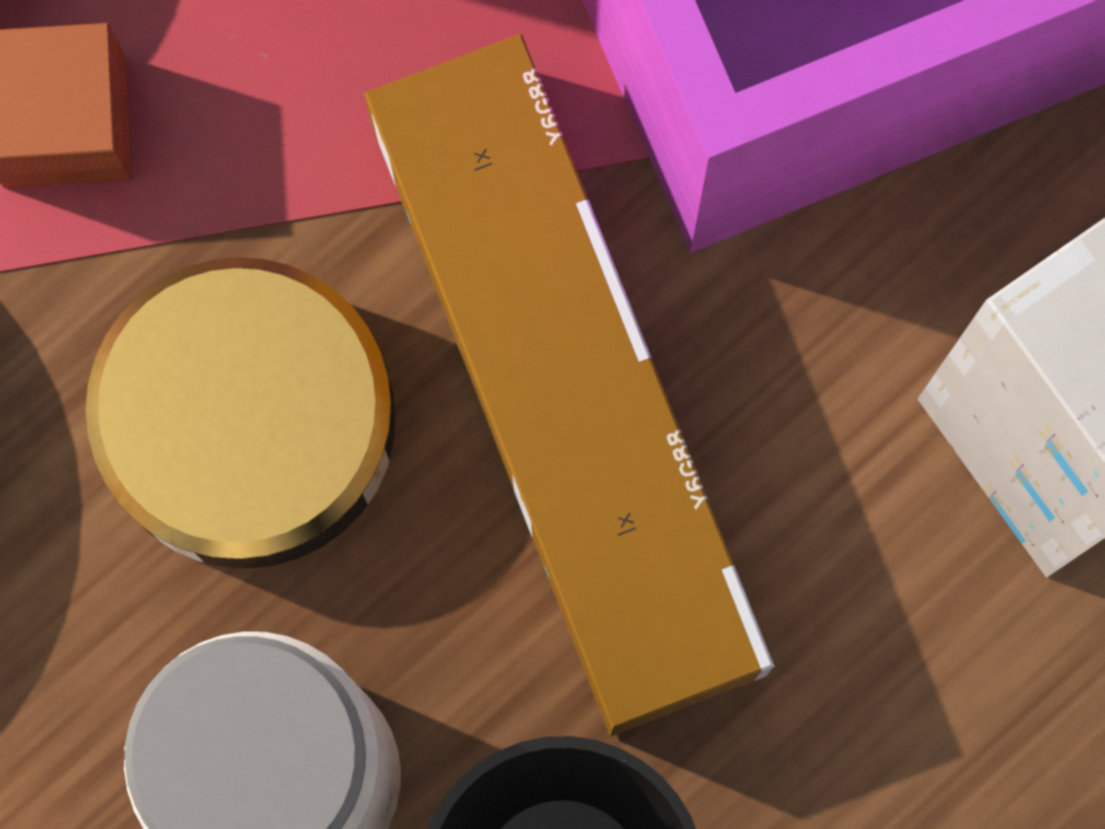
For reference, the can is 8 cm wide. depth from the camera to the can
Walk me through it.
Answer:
Actual size = 8.0 cm (given)
Edges: (132, 302), (352, 521)
Apparent size = √((352 - 132)² + (521 - 302)²) = 310 px
Focal length ≈ 3200 px
Depth = focal length × actual size / apparent size = 3200 × 8.0 / 310 = 82.6 cm
